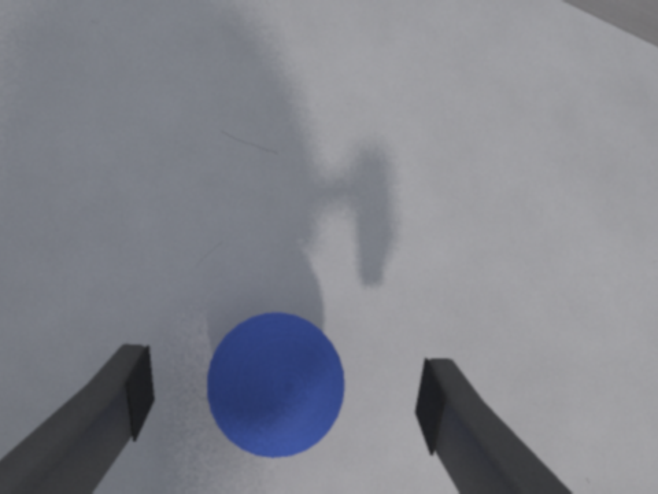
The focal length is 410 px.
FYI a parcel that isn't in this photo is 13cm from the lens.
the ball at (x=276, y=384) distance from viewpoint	10.8cm.
